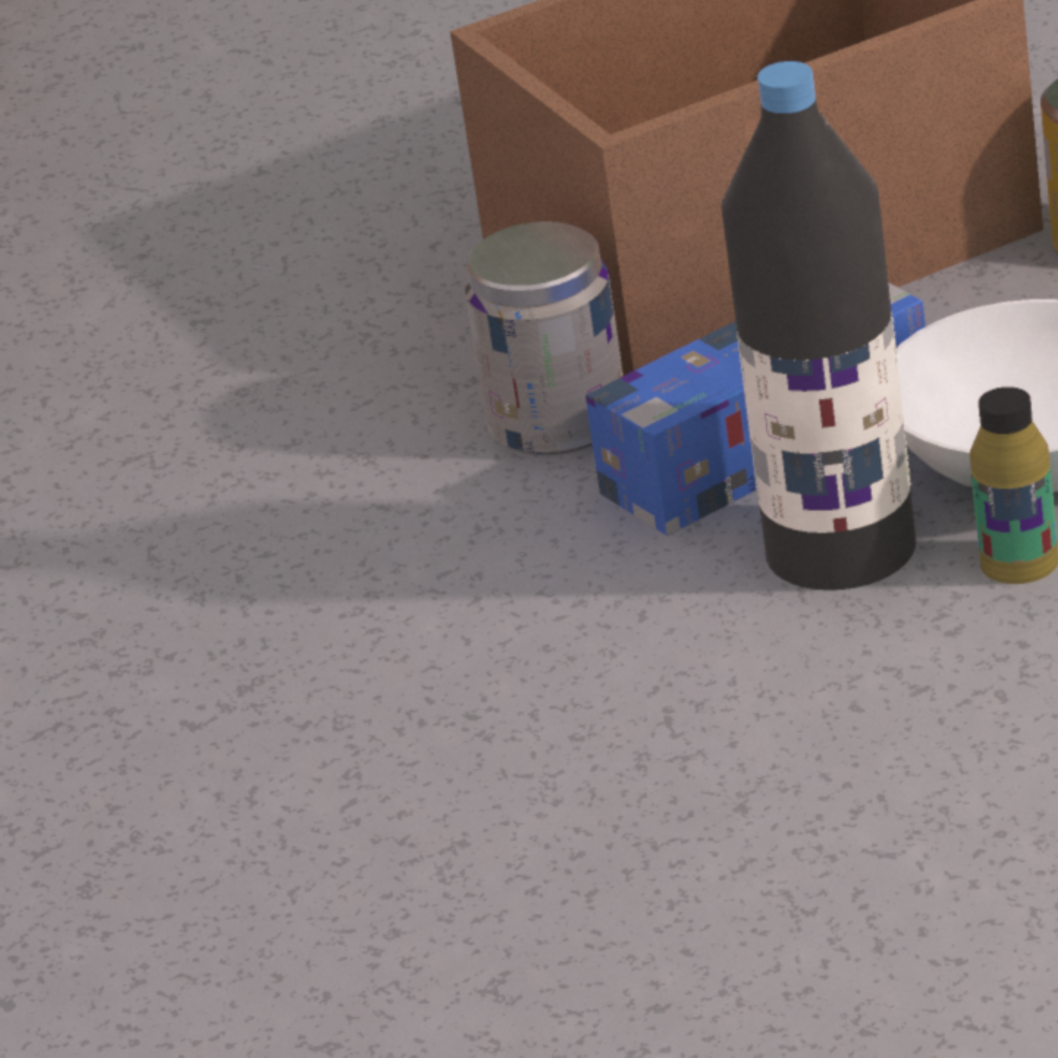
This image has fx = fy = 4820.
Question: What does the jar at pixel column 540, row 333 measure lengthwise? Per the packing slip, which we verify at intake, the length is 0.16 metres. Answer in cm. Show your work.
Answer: Actual size = 16.0 cm (your figure)
No estimate is needed, so the answer is 16.0 cm.
